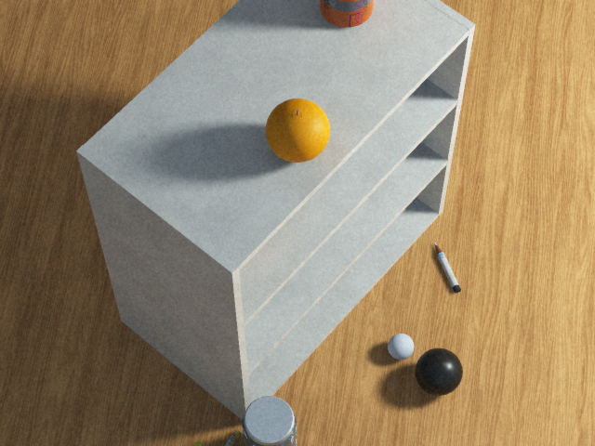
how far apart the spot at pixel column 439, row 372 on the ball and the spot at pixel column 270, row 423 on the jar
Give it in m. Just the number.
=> 0.28
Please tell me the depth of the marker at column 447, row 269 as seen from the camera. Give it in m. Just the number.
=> 2.33
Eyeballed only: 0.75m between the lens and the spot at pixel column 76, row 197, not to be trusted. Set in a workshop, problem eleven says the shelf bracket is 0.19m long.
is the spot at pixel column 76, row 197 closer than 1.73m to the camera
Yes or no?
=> No.
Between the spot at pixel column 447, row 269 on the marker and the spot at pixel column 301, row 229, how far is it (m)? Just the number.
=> 0.42
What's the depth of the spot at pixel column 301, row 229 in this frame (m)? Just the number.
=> 1.98
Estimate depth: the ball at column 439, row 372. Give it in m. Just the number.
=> 2.19
